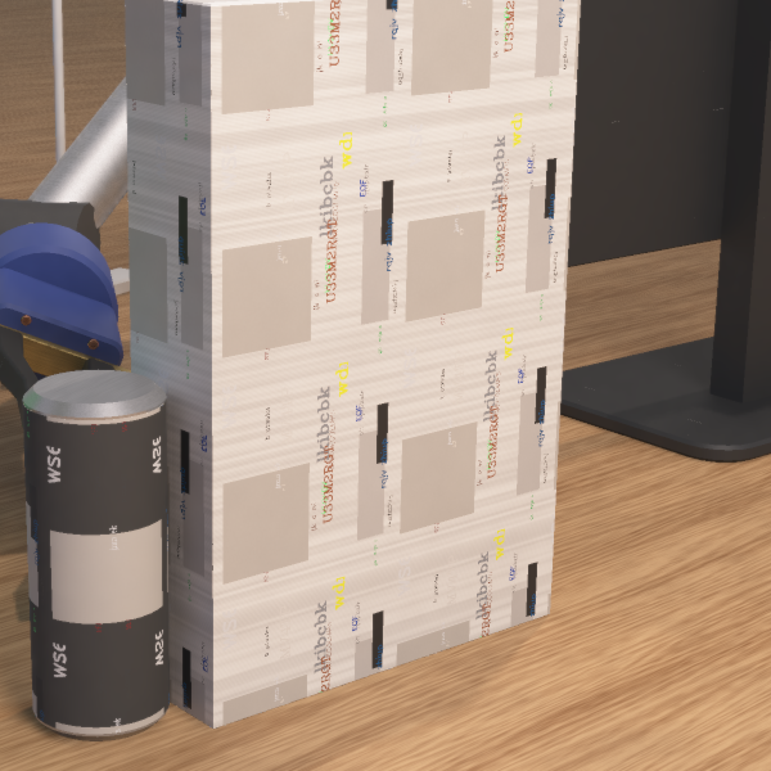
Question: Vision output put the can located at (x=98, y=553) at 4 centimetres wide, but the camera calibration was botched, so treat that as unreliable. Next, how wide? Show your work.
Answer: Distance ≈ 70.8 cm
Edge pixels: (28, 556), (167, 554)
Apparent span = √((167 − 28)² + (556 − 554)²) = 139 px
Focal length ≈ 1890 px
Physical span = distance × apparent span ÷ focal length = 70.8 × 139 ÷ 1890 = 5.2 cm
